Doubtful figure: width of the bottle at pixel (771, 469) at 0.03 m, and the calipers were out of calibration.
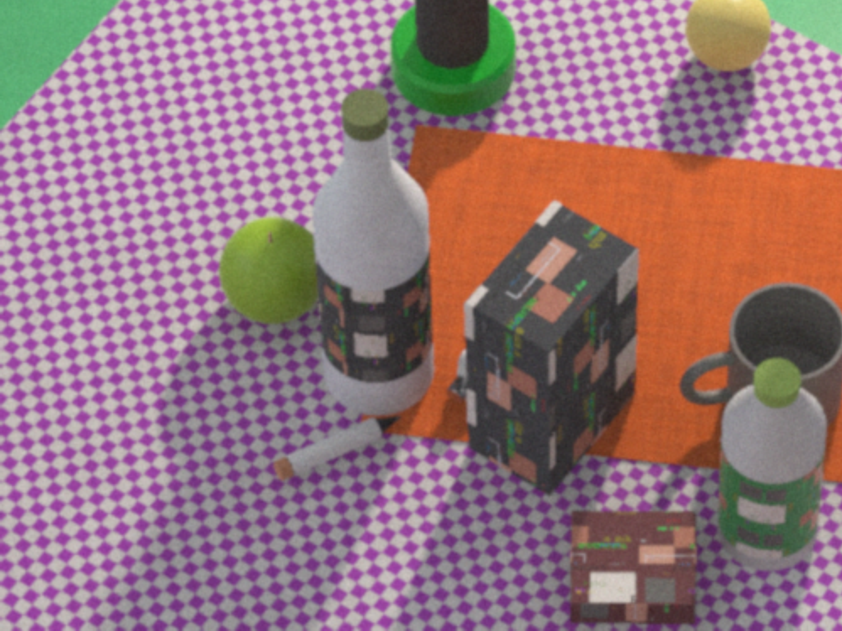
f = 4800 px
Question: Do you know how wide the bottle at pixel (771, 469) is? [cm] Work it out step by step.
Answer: Distance from the camera ≈ 313.5 cm
Edge pixels: (722, 461), (823, 467)
Span in the image = √((823 − 722)² + (467 − 461)²) = 101 px
Actual span = distance from the camera × span in the image / focal length = 313.5 × 101 / 4800 = 6.6 cm
